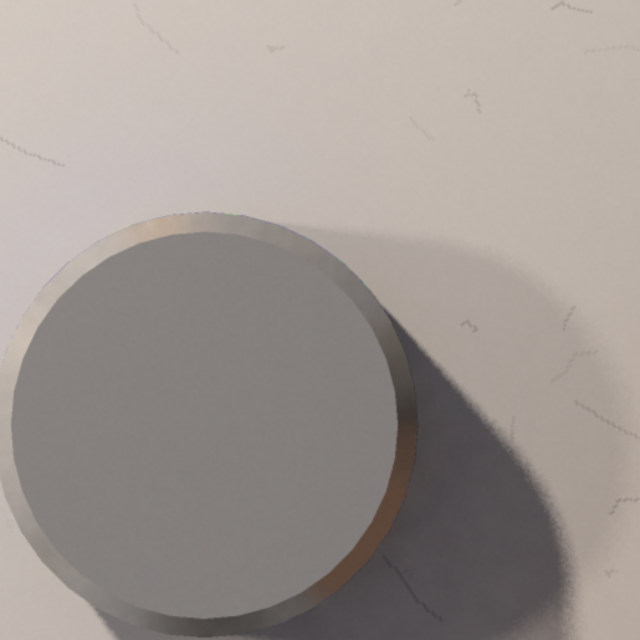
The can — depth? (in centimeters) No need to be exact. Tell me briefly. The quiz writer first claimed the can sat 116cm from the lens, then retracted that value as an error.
Approximately 85cm.
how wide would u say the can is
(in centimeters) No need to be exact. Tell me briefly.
8cm, roughly.
